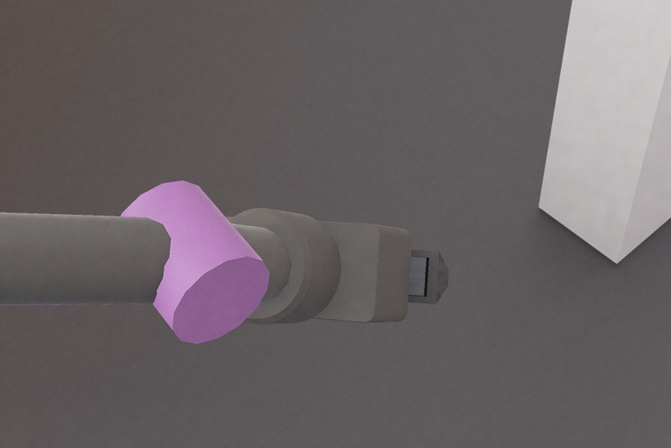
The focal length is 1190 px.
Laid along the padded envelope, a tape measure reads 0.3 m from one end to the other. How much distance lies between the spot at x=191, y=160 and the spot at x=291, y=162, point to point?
0.18 m
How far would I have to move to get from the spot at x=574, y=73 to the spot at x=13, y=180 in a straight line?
1.005 m
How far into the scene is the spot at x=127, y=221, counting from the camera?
0.551 m
